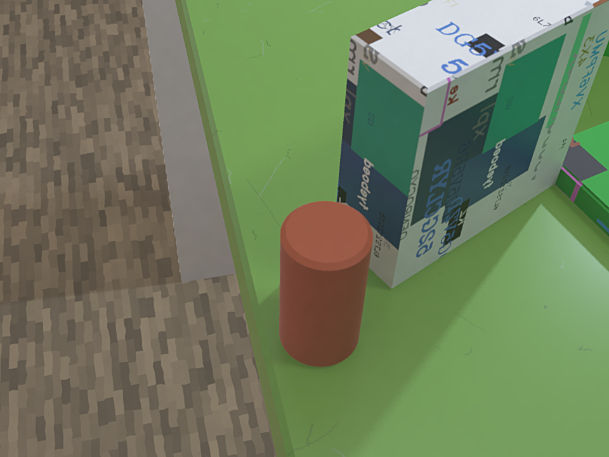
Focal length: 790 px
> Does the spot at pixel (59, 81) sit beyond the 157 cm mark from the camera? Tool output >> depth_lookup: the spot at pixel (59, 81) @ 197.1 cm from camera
yes
